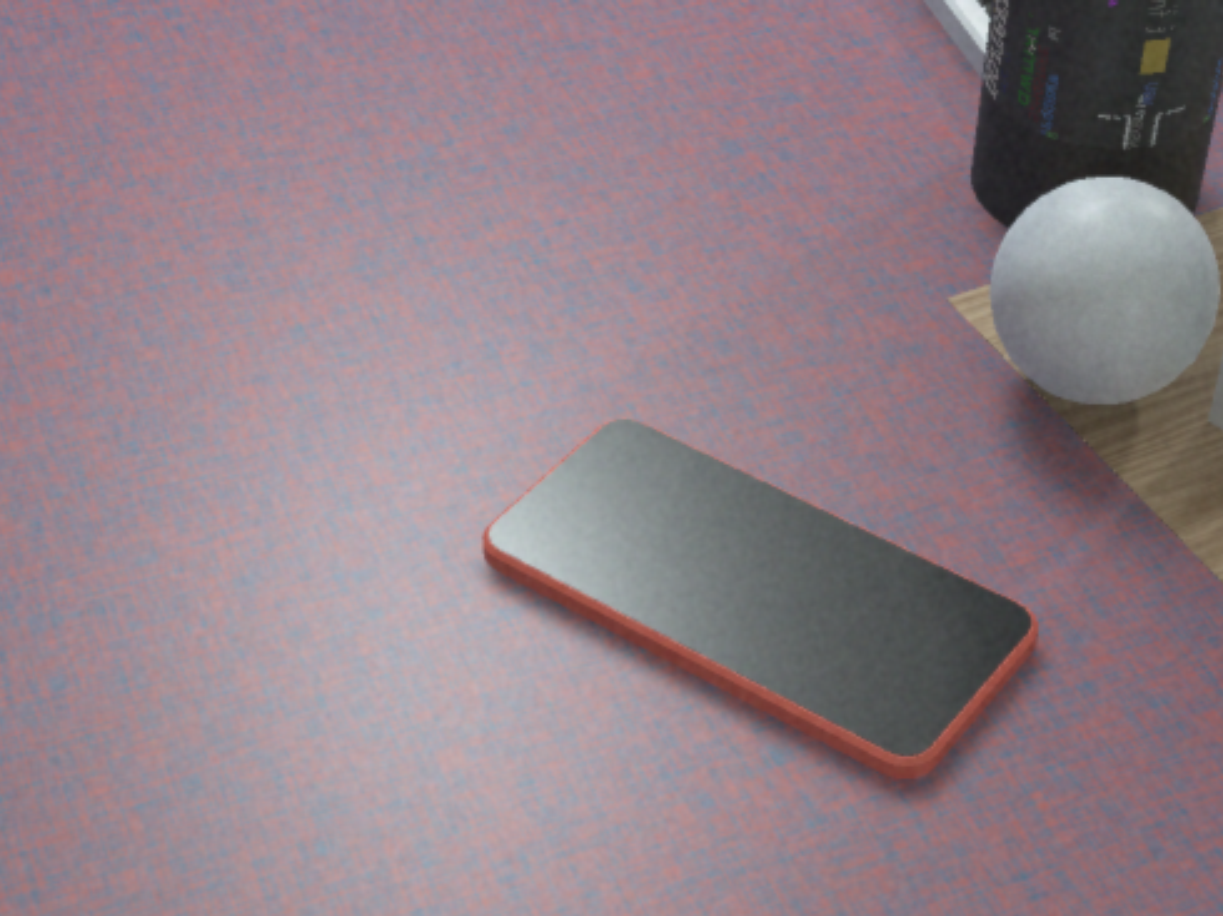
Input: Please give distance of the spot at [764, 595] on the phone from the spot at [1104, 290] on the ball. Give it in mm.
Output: My estimate is 131 mm.
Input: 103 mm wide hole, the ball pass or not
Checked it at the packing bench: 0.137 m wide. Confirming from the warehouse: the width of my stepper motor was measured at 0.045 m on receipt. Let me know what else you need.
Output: No
